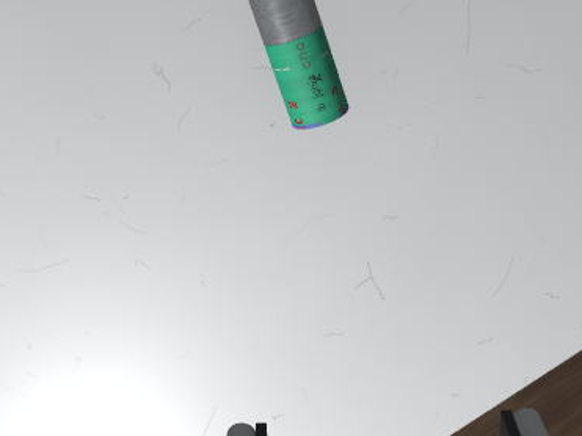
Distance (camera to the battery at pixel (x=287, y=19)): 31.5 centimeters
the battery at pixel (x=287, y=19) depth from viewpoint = 31.5 centimeters
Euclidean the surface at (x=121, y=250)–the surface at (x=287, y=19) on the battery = 11.4 centimeters
